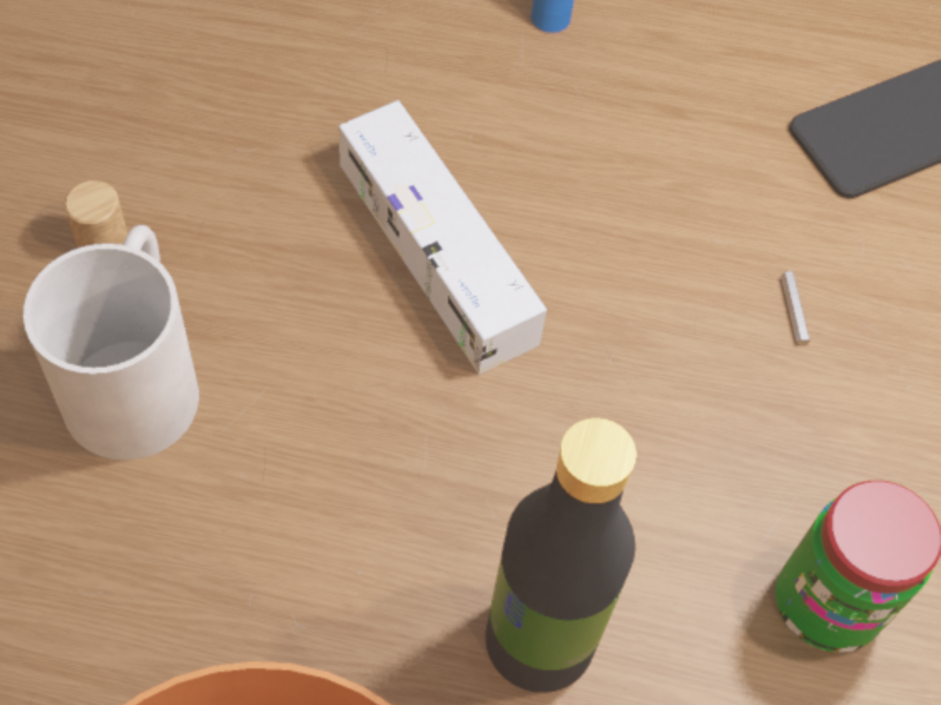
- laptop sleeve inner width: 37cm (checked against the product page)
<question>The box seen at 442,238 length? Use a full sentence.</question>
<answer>The longest visible dimension of the box seen at 442,238 is 18.4cm.</answer>
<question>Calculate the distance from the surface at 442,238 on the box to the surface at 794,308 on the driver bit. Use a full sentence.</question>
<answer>The 3D distance between the surface at 442,238 on the box and the surface at 794,308 on the driver bit comes to 22.2cm.</answer>
